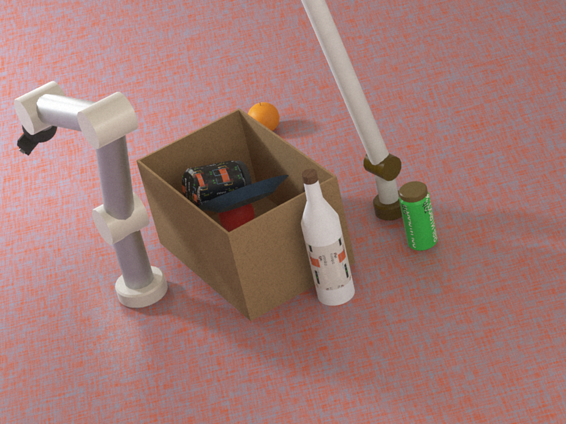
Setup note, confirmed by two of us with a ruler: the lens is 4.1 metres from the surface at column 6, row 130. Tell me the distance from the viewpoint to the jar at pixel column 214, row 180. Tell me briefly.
3.5 metres.
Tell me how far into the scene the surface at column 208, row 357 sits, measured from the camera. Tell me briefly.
3.3 metres.
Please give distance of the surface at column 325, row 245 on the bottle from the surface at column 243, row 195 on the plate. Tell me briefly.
0.2 metres
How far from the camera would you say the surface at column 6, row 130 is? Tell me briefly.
4.1 metres from the camera.
